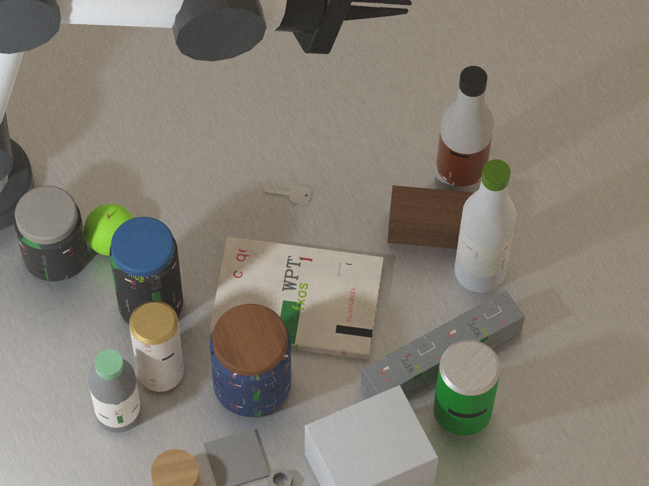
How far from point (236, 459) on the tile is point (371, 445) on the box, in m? around 0.17 metres
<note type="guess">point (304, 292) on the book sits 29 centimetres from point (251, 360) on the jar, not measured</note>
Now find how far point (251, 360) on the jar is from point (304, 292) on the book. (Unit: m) around 0.18 metres
